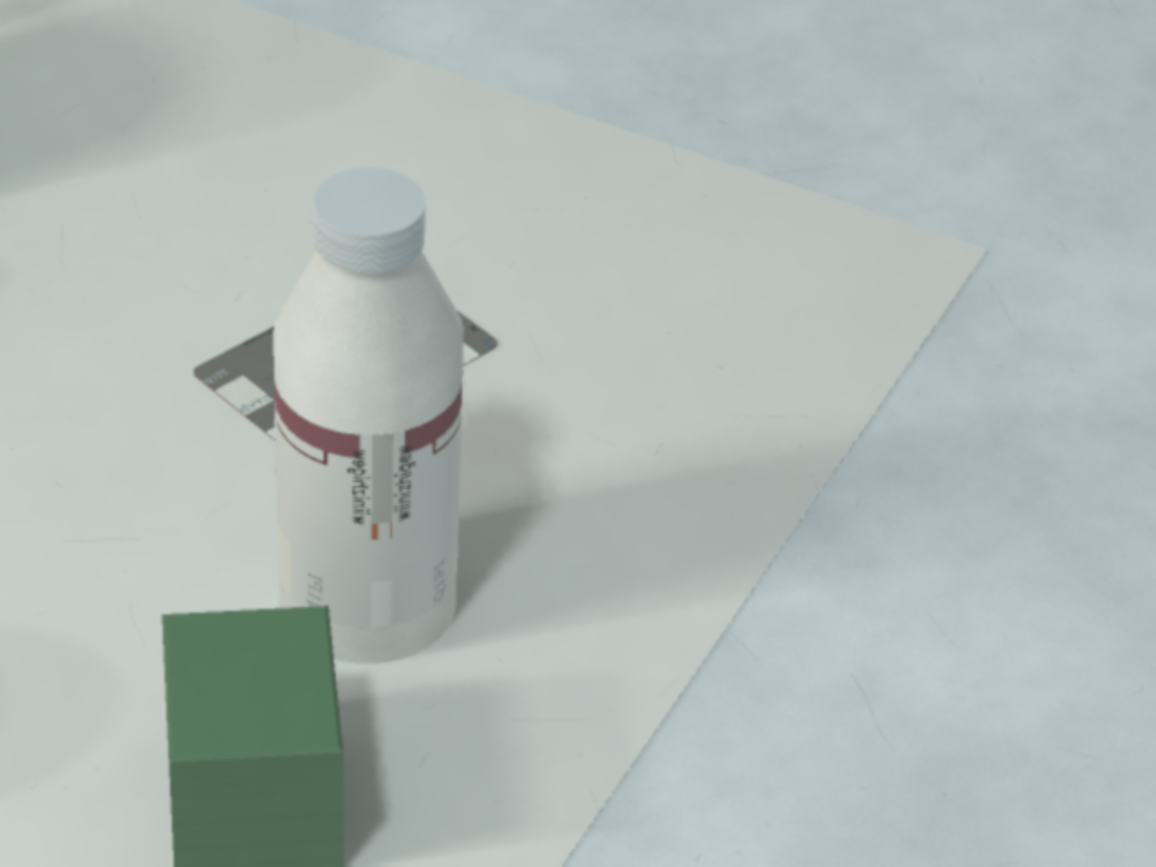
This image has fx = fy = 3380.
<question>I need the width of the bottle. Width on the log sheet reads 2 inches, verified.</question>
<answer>2 inches</answer>
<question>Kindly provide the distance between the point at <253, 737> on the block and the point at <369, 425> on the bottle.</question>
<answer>about 3.6 inches</answer>
